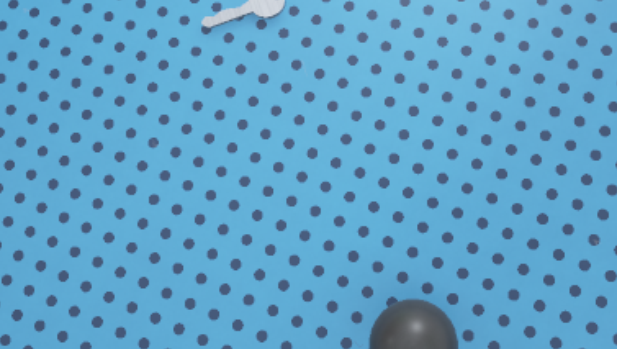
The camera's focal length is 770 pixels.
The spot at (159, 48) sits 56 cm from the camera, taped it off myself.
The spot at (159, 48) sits 56 cm from the camera.
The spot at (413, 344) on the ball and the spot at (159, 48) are 27.6 cm apart.
